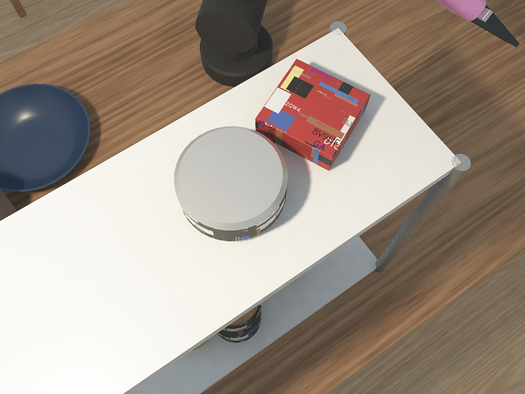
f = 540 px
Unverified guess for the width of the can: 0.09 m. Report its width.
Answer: 0.08 m
